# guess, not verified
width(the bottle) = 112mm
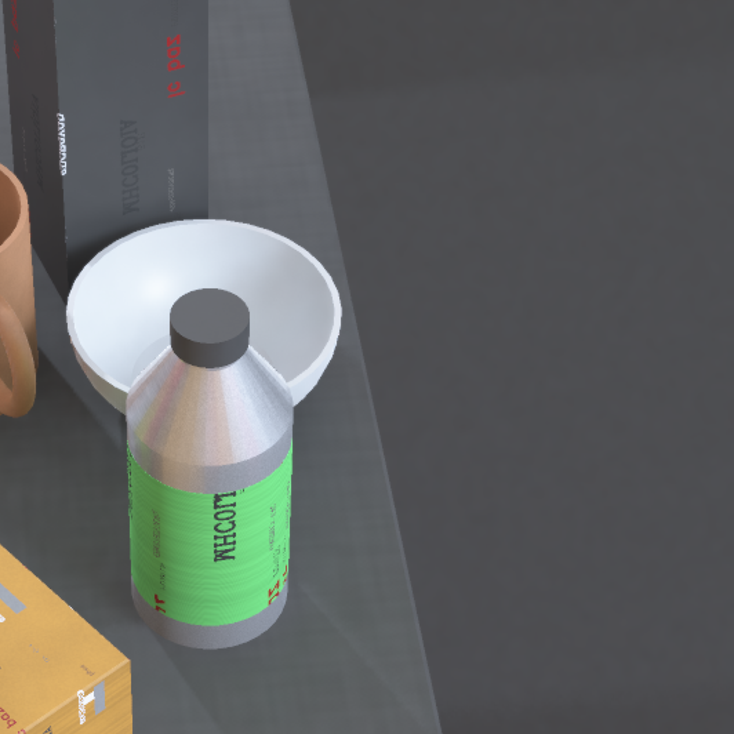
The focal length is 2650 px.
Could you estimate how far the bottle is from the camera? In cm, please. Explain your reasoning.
Real size ≈ 6.3 cm
Opposite edges: (129, 468), (290, 468)
Apparent size = 290 − 129 = 161 px
Distance from the camera = focal length × real size ÷ apparent size = 2650 × 6.3 ÷ 161 = 103.7 cm
